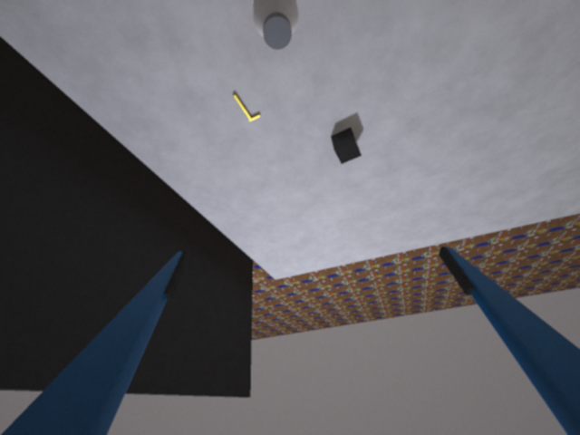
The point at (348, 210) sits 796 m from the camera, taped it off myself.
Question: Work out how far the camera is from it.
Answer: Roughly 796mm. The 796 m figure must have the wrong number or unit.

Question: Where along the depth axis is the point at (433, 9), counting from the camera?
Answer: Approximately 401mm

